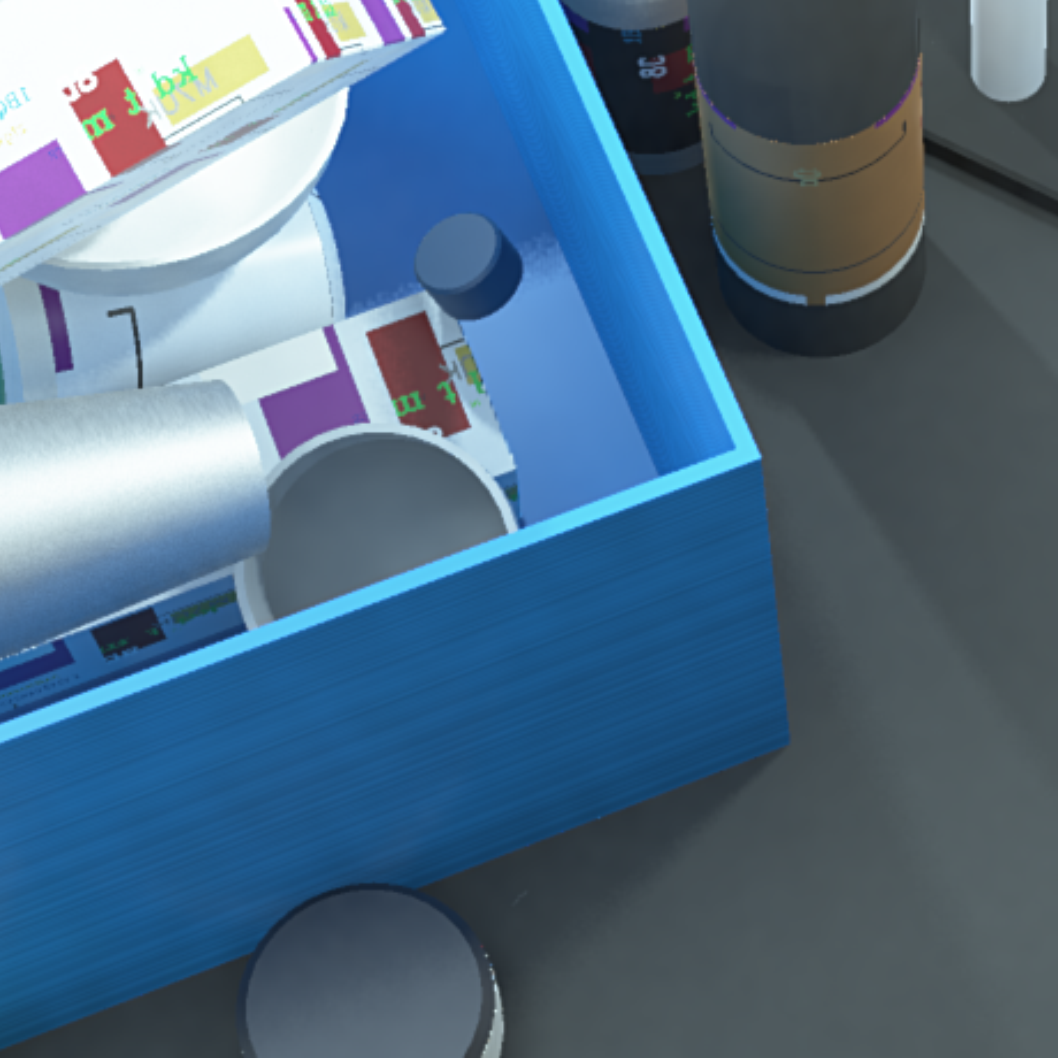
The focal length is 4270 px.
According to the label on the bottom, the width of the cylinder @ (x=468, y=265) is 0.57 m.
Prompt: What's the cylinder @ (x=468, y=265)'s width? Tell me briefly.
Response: That 0.57 m doesn't fit this picture. I'd estimate 0.031 m.

